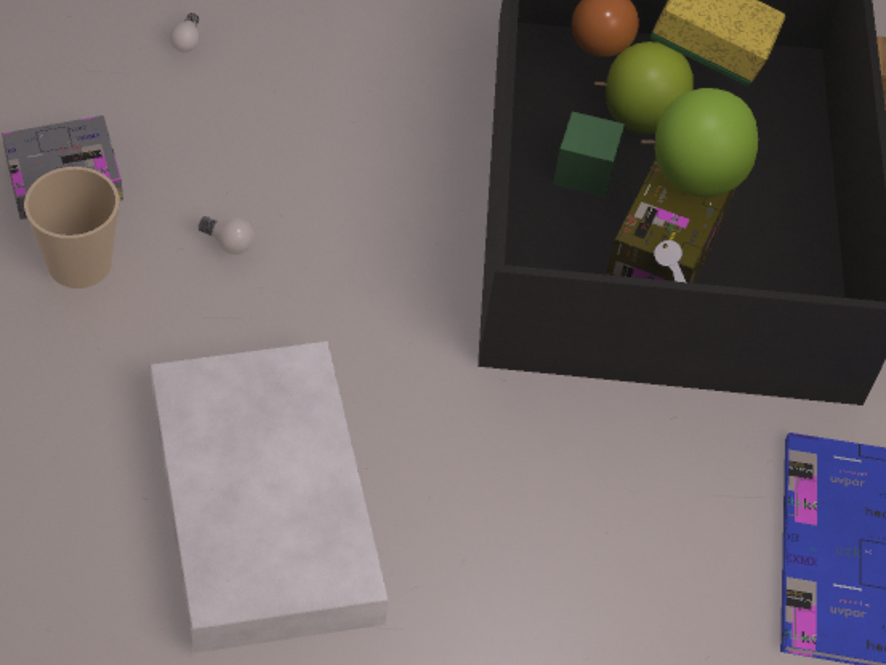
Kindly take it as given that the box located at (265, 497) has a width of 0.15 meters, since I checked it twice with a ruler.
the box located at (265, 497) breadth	0.15 meters
